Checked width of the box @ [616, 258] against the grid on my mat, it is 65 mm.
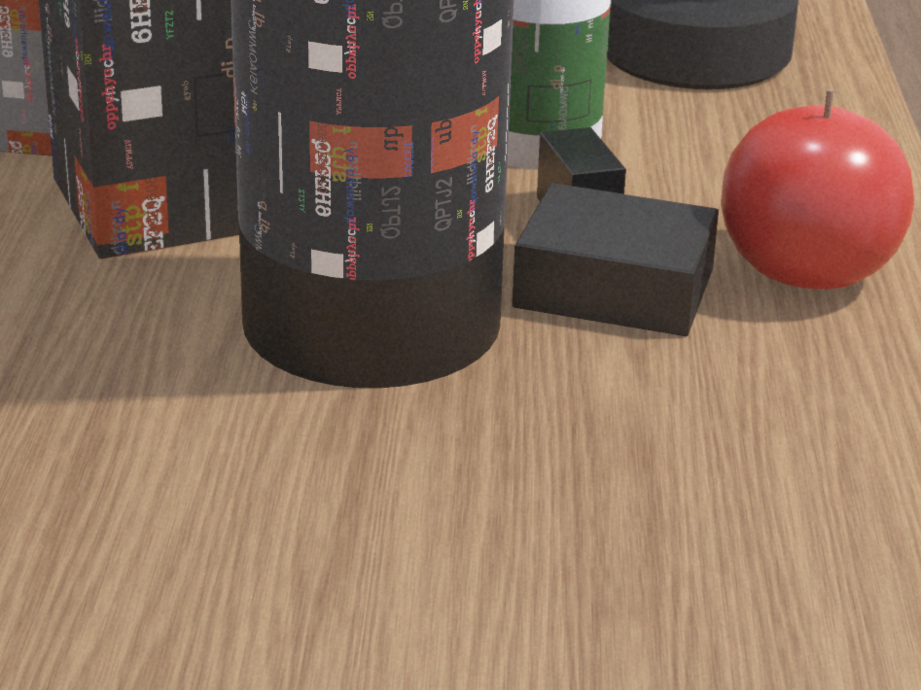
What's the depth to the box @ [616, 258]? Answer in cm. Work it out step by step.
Physical span = 6.5 cm (your figure)
Edge pixels: (516, 241), (710, 274)
Span in pixels = √((710 − 516)² + (274 − 241)²) = 197 px
Focal length ≈ 1910 px
Distance = focal length × physical span ÷ span in pixels = 1910 × 6.5 ÷ 197 = 63.0 cm
